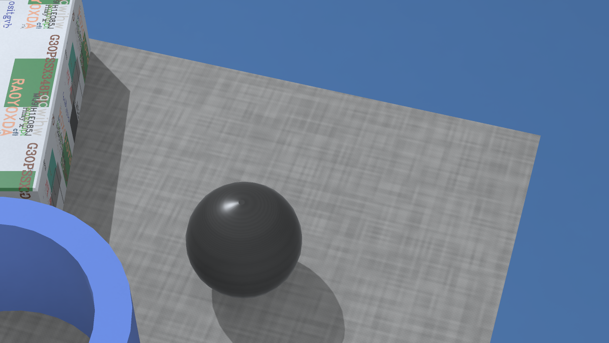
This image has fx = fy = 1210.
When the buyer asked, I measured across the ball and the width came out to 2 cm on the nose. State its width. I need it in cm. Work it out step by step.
Physical size = 2.0 cm (as stated)
So the width is 2.0 cm.
